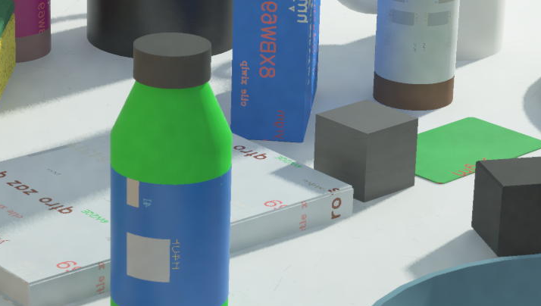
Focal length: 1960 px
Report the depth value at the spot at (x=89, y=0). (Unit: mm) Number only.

1131

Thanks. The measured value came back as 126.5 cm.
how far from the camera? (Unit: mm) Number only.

1265

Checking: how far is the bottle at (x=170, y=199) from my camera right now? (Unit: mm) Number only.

836

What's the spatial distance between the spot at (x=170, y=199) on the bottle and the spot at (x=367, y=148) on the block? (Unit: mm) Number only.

208

